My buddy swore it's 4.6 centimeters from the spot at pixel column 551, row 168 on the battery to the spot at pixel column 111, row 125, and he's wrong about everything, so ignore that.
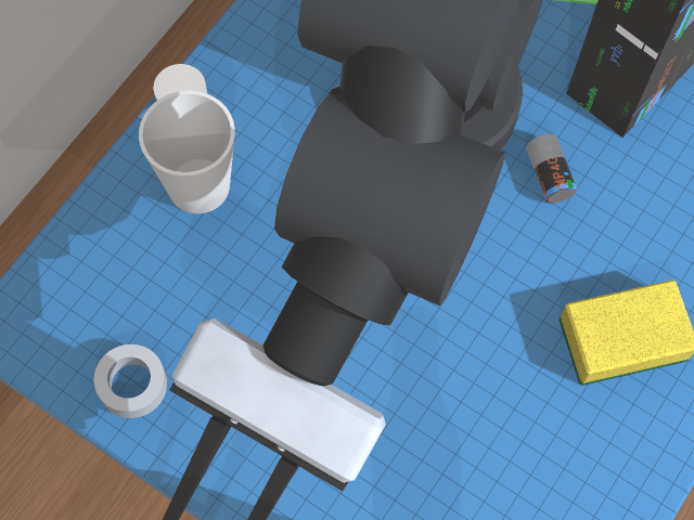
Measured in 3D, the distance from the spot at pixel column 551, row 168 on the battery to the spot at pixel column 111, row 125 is 88.6 centimeters.
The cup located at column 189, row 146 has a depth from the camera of 101.3 centimeters.
